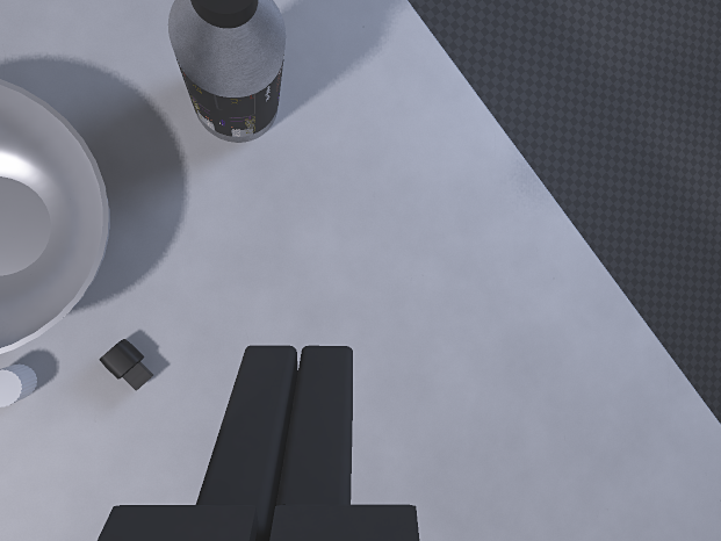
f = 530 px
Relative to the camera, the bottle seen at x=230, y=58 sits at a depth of 10 inches.
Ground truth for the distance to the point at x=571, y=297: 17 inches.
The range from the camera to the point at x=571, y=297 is 17 inches.
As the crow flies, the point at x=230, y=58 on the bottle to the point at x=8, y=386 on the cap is 9.6 inches.
